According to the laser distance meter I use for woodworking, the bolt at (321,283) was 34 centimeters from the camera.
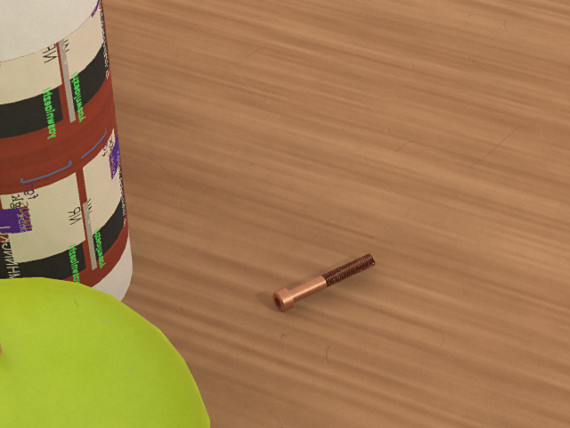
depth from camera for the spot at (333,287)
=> 34.5 centimeters.
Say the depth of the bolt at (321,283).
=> 34 centimeters.
